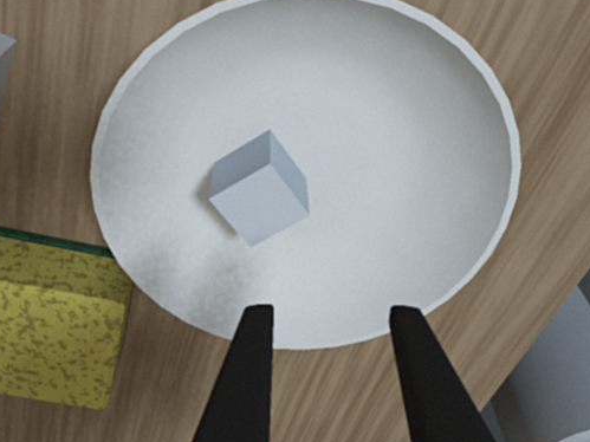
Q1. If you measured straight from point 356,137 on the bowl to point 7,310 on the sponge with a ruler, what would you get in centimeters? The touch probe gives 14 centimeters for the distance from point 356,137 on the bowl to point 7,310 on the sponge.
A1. It comes to 14 cm.

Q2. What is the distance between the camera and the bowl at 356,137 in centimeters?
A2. Depth: 21.1 cm.

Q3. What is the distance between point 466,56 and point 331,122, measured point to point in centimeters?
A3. Straight line: 5.3 cm.

